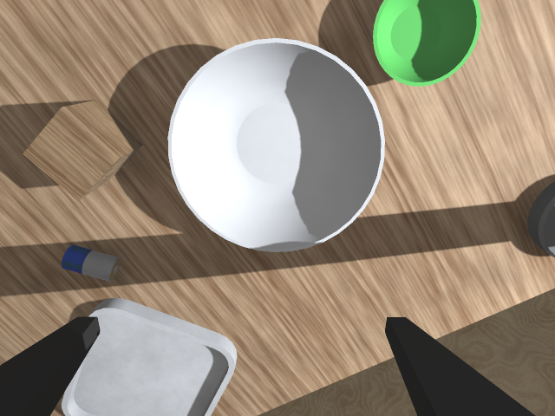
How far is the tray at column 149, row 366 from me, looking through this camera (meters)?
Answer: Approx. 0.448 m.
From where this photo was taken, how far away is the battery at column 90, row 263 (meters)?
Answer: Approx. 0.37 m.
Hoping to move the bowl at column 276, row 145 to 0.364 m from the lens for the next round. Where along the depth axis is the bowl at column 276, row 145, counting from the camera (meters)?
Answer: Approx. 0.337 m.
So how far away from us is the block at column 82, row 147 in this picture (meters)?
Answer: Approx. 0.291 m.
